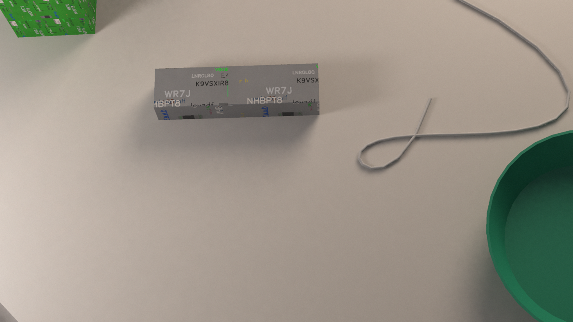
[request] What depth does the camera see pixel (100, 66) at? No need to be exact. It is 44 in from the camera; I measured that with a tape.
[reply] That's 44 in.
